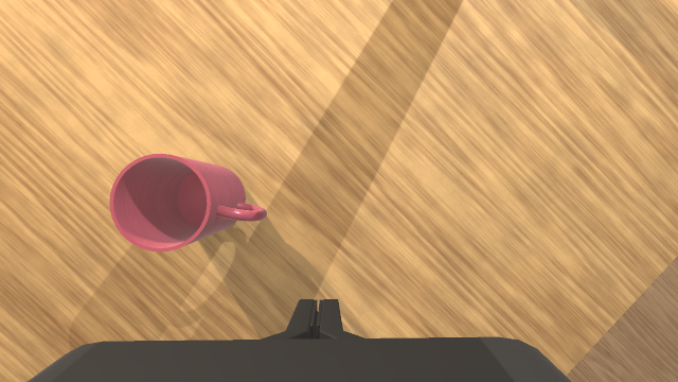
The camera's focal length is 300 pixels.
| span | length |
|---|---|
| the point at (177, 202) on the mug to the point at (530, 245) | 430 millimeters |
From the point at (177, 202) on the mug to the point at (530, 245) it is 430 millimeters.
